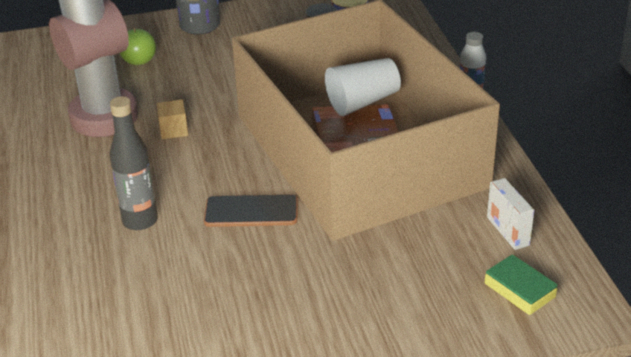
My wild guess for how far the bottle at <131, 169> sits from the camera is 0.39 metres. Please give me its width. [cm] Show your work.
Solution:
Distance from the camera ≈ 163.4 cm
Edges: (112, 166), (148, 160)
Size in pixels = √((148 − 112)² + (166 − 160)²) = 36 px
Focal length ≈ 1040 px
Physical size = distance from the camera × size in pixels ÷ focal length = 163.4 × 36 ÷ 1040 = 5.7 cm
